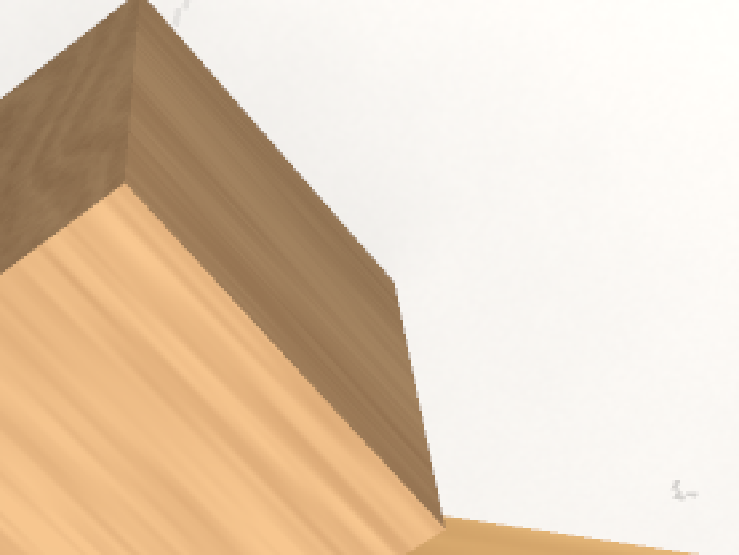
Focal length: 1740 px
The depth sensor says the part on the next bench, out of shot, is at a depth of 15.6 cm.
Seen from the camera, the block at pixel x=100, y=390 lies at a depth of 11.4 cm.
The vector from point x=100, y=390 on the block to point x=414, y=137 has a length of 4.2 cm.
